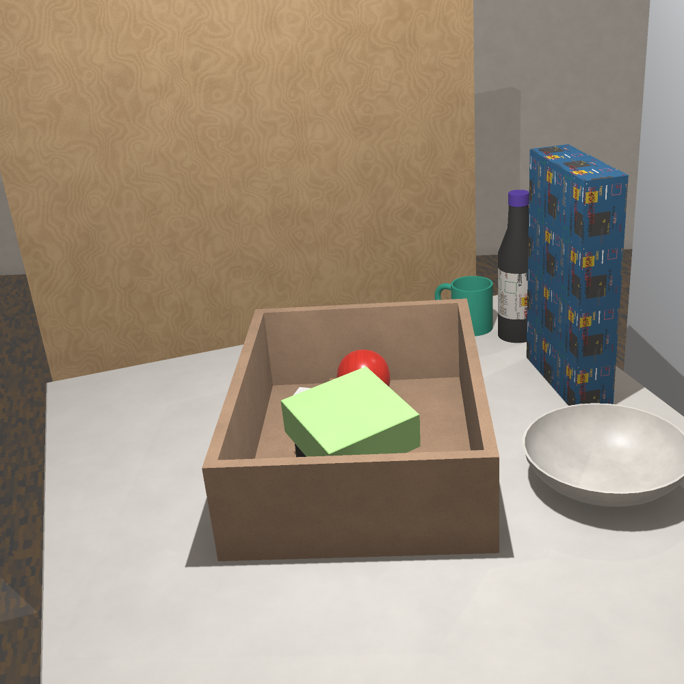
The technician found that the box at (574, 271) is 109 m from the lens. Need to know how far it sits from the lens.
That 109 m doesn't fit this picture. I'd estimate 109 centimeters.
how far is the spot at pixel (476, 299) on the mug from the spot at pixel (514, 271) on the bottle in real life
8.4 centimeters
